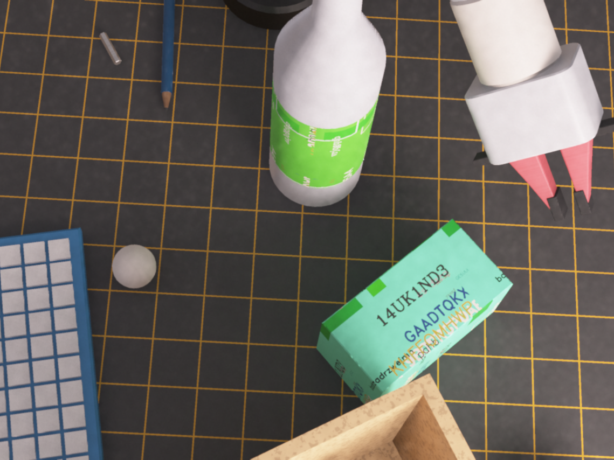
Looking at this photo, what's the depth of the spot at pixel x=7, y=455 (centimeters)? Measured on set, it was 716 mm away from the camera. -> 71.6 centimeters
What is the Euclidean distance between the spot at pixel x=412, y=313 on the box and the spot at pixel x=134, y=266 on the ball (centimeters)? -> 18 centimeters
